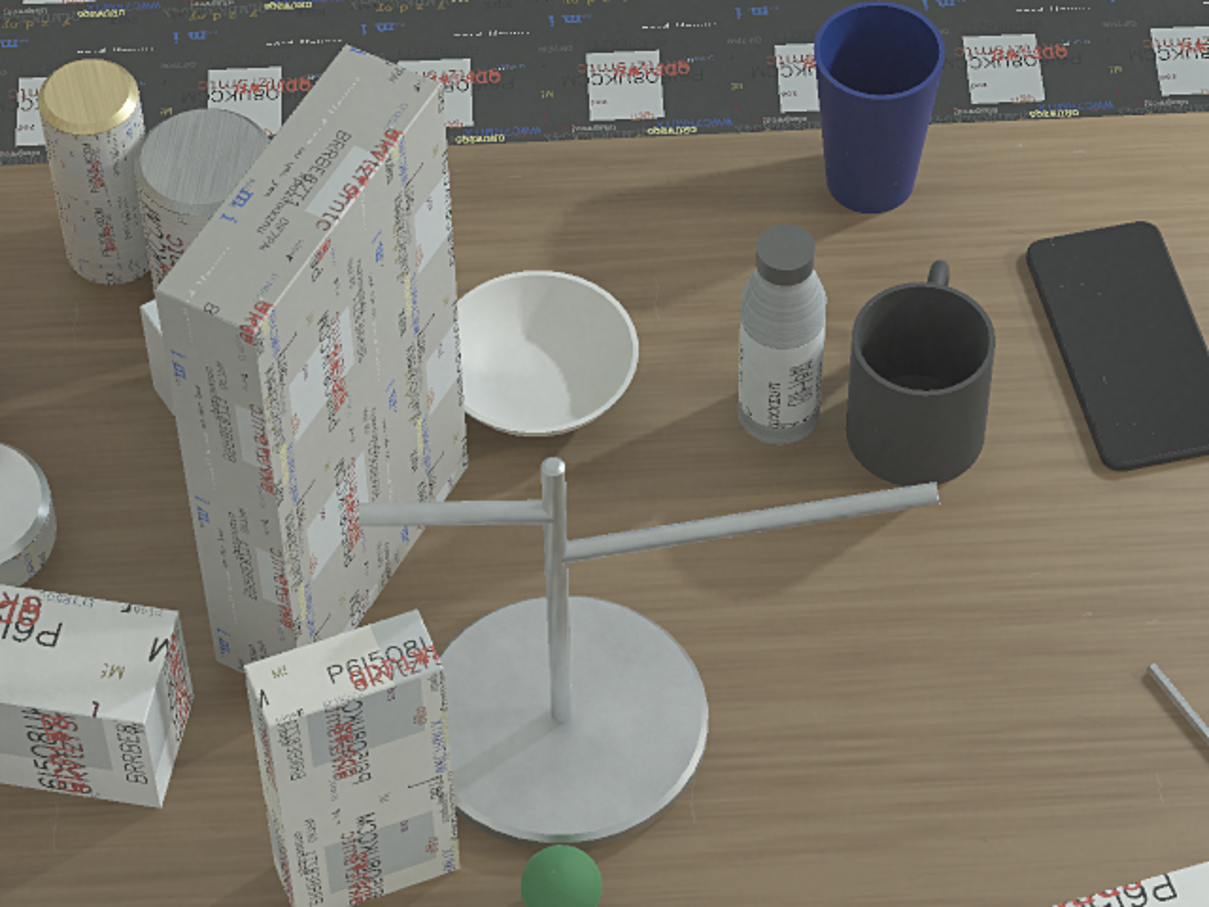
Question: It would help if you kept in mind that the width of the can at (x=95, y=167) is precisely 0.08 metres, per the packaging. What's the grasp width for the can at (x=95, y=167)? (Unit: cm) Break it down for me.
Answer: Physical size ≈ 8.0 cm (as stated)
So the width is 8.0 cm.
